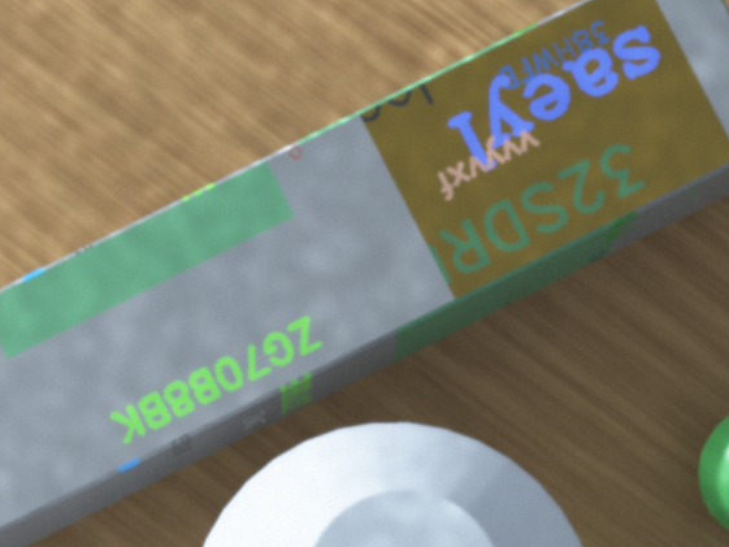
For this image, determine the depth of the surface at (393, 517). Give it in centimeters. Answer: 65.4
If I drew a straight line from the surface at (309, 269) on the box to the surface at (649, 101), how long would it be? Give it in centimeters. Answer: 7.3
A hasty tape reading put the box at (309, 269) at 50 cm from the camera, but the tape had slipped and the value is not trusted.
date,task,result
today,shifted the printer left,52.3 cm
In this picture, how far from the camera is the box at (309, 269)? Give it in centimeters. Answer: 83.6
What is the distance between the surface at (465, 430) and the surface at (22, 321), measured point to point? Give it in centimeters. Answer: 9.7
